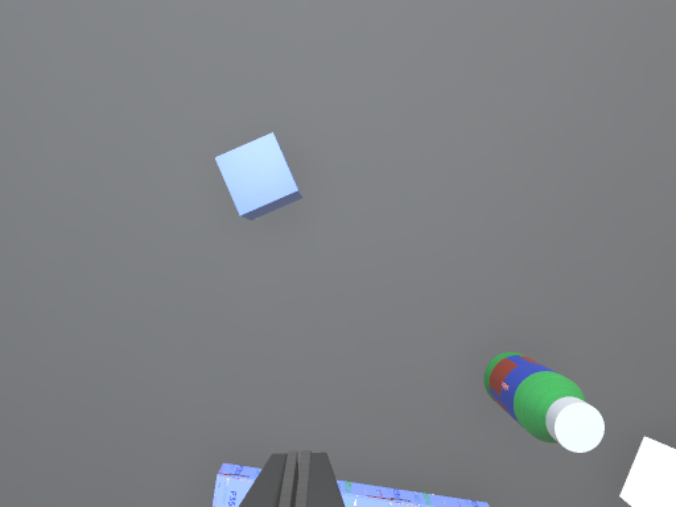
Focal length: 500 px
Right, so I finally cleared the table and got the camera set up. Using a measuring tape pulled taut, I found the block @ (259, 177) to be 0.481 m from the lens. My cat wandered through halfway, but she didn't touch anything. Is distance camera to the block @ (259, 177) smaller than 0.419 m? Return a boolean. False
